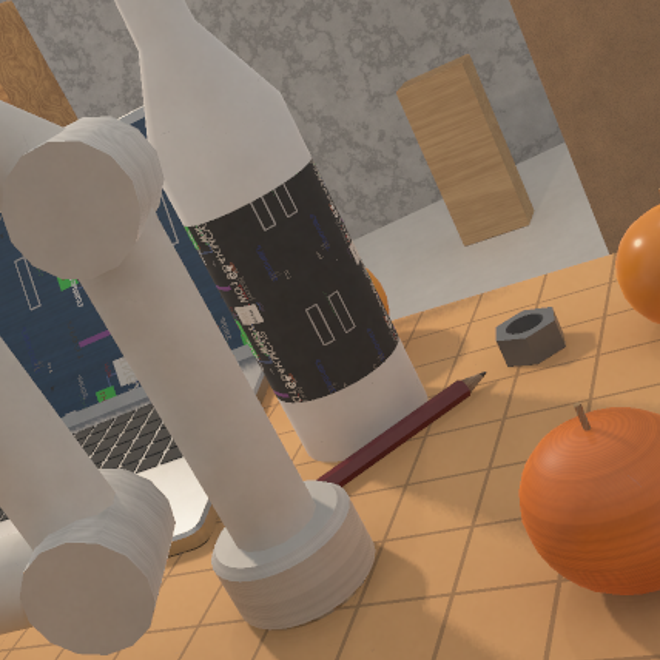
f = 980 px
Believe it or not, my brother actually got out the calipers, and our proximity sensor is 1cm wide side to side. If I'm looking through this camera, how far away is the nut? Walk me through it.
Actual size: about 3.2 cm
Edge pixels: (502, 351), (558, 323)
Apparent size = sqrt((558 - 502)^2 + (351 - 323)^2) = 63 px
Distance from the camera = focal length * actual size / apparent size = 980 * 3.2 / 63 = 49.8 cm
